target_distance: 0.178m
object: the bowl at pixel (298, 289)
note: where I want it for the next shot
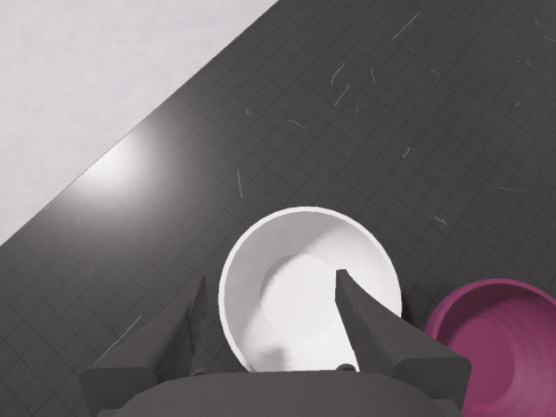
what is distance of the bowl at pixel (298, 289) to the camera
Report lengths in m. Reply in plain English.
0.216m.
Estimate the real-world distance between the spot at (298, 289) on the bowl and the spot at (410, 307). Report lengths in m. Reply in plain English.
I get 0.083m.
